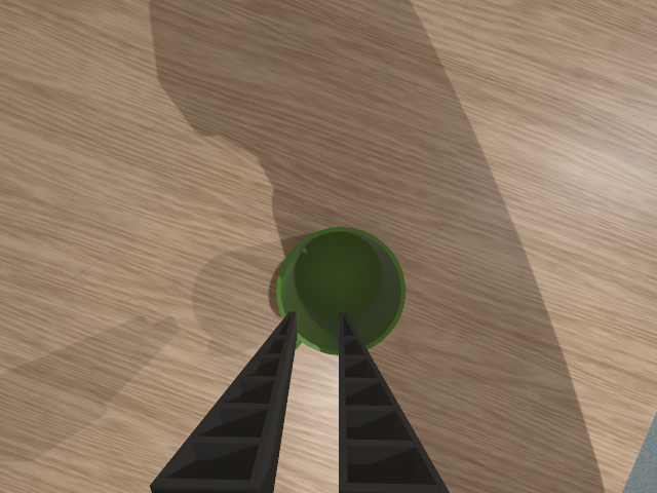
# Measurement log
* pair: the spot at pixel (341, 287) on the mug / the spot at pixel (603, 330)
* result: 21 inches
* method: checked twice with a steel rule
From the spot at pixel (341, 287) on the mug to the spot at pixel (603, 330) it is 21 inches.
